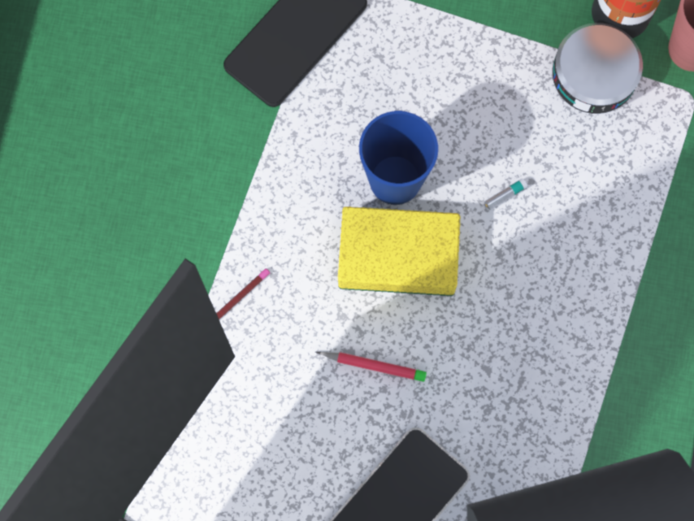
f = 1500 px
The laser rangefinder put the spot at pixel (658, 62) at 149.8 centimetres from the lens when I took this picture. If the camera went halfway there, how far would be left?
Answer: 74.9 centimetres
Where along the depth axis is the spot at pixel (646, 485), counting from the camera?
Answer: Approx. 78.6 centimetres
